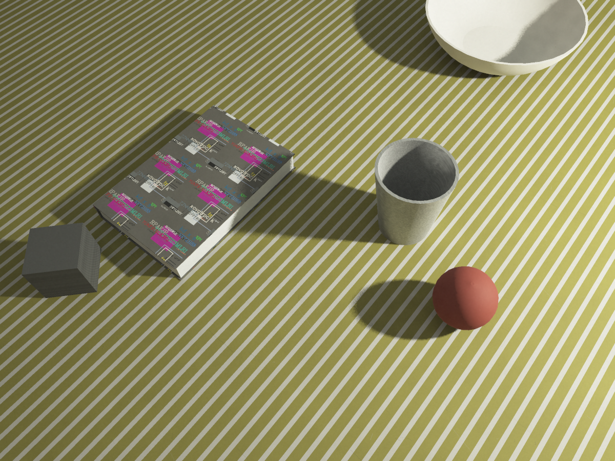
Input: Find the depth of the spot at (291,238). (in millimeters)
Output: 546
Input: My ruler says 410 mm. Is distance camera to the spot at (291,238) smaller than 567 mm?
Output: Yes
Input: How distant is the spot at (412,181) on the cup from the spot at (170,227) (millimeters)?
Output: 185
